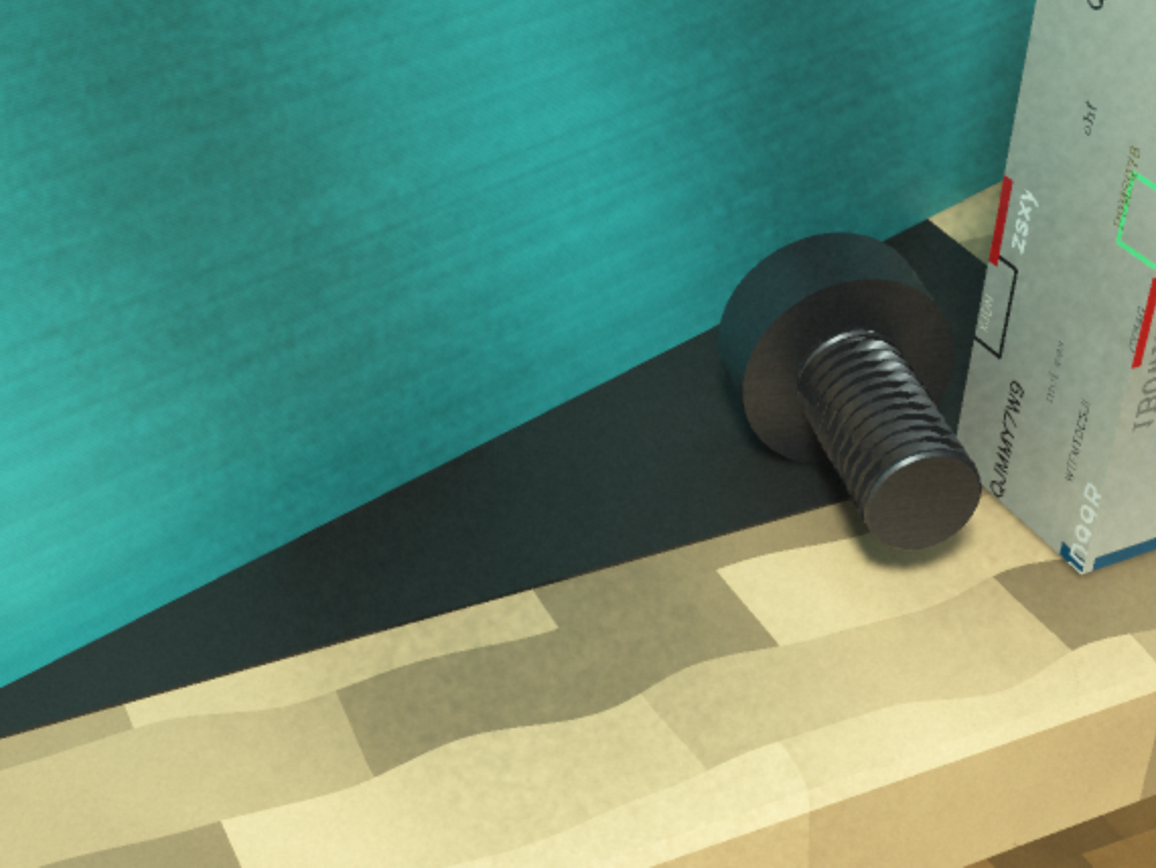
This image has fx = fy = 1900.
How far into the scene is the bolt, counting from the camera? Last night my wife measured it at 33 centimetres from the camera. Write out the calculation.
Depth ≈ 33.0 cm, as given
No estimate is needed, so the answer is 33.0 cm.
